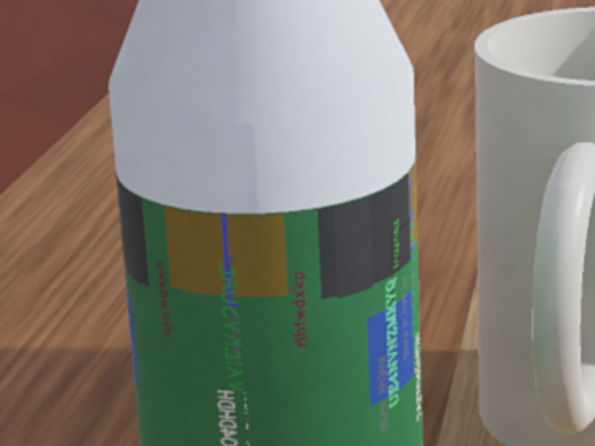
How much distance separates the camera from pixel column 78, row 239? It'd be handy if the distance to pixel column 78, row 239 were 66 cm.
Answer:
57.3 cm.
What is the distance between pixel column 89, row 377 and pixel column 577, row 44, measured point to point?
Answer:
15.5 cm.
